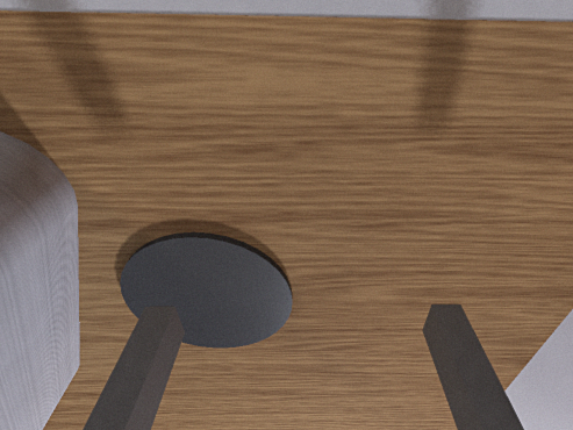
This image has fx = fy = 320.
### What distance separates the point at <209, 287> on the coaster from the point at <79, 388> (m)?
About 0.165 m.

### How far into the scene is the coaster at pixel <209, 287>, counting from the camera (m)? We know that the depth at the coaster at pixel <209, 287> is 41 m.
Roughly 0.166 m. The 41 m figure must have the wrong number or unit.

